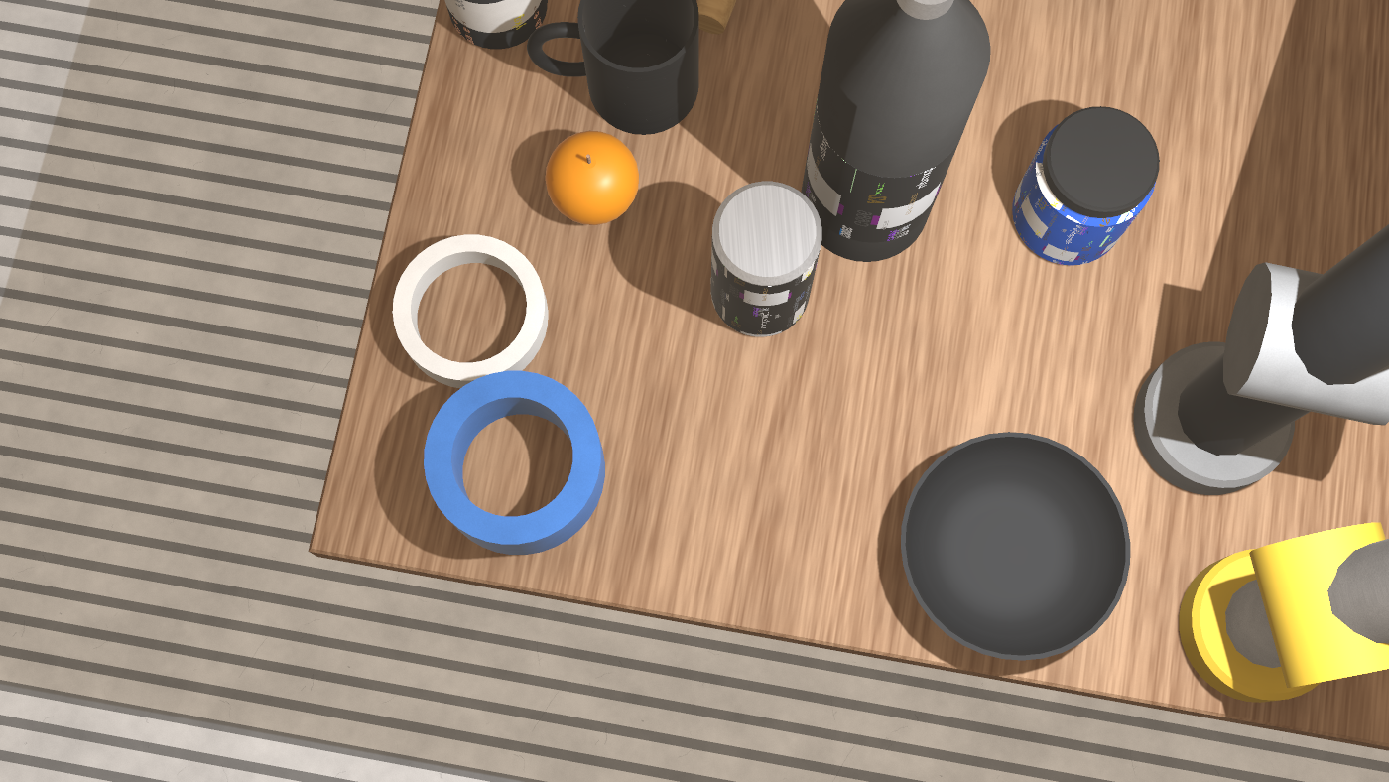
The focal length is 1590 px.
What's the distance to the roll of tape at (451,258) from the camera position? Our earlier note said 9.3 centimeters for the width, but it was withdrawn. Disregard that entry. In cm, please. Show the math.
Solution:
Physical span ≈ 9.9 cm
Endpoints: (396, 329), (542, 287)
Apparent span = √((542 - 396)² + (329 - 287)²) = 152 px
Depth = focal length · physical span / apparent span = 1590 · 9.9 / 152 = 103.6 cm
